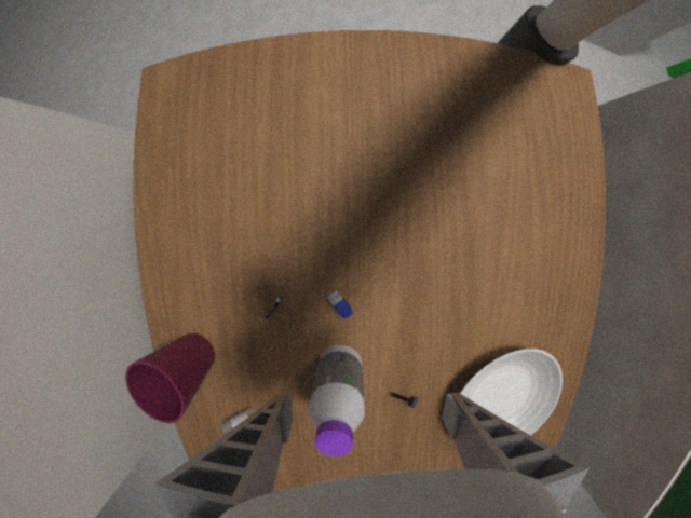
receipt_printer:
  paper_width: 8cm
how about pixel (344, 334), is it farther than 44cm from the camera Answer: No
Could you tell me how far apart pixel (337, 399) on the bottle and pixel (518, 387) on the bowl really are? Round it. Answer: It's about 27cm.
